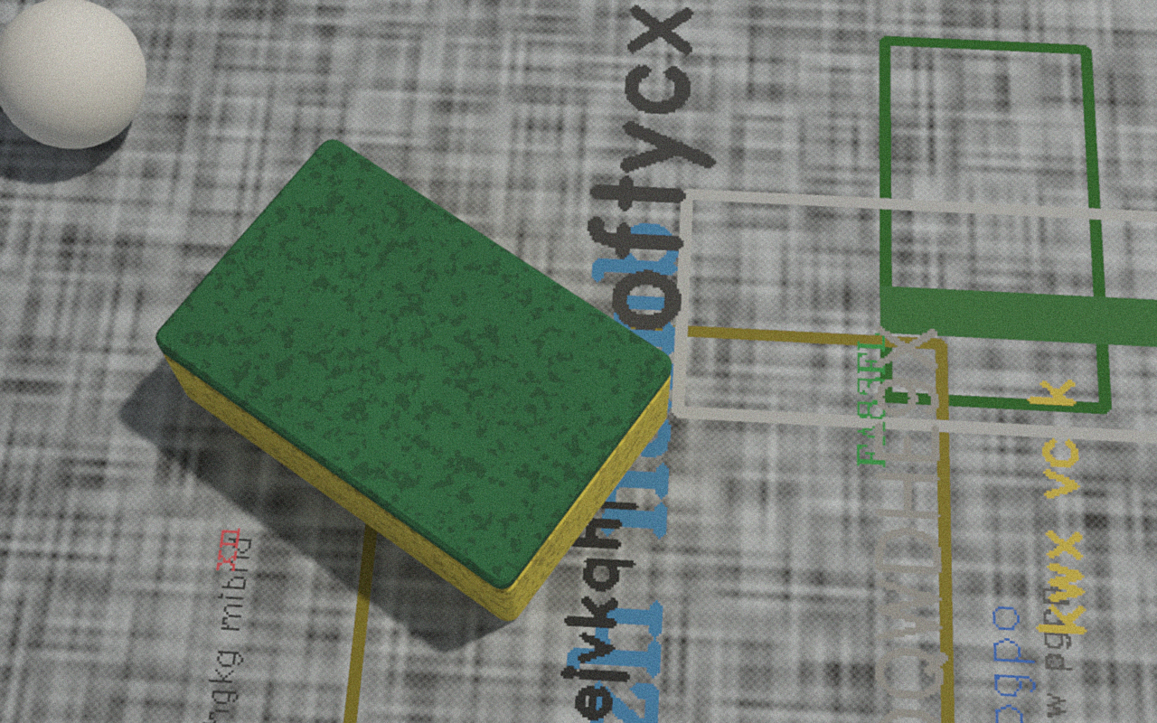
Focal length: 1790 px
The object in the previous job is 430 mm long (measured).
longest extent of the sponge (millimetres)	111
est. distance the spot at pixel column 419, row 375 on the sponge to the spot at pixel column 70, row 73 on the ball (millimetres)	125
